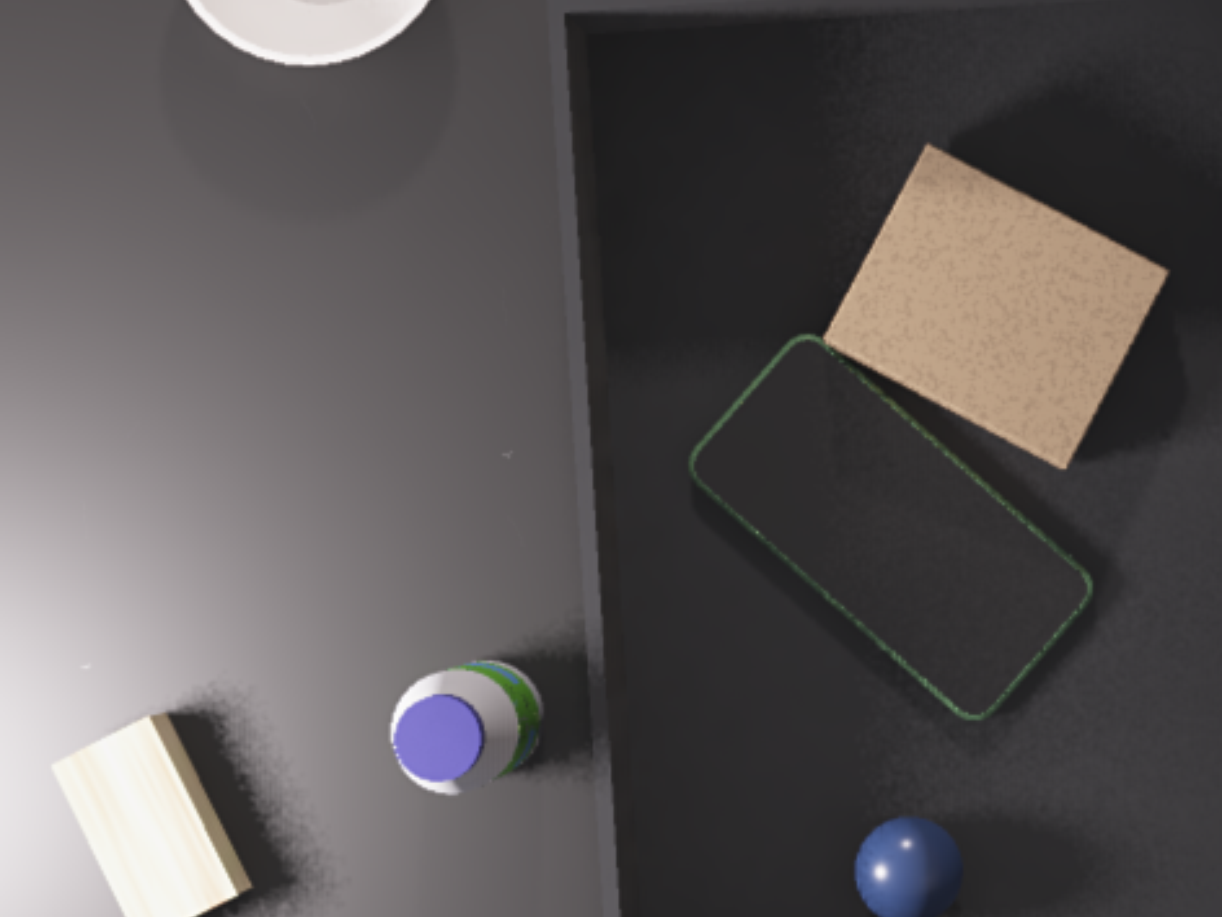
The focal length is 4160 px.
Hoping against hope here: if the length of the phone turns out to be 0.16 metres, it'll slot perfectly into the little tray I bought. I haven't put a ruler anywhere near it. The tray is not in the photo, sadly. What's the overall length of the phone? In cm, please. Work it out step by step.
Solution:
Distance from the camera: about 155.8 cm
Endpoints: (743, 397), (1040, 659)
Apparent size = sqrt((1040 - 743)^2 + (659 - 397)^2) = 396 px
True size = distance from the camera * apparent size / focal length = 155.8 * 396 / 4160 = 14.8 cm
